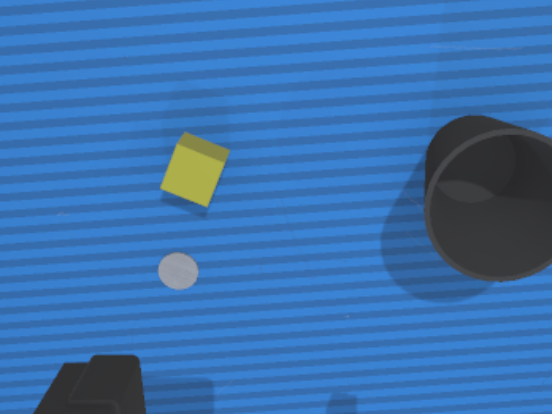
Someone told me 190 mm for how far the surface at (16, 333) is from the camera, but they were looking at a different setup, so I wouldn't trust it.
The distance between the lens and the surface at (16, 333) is 516 mm.
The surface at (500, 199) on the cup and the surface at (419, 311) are 95 mm apart.
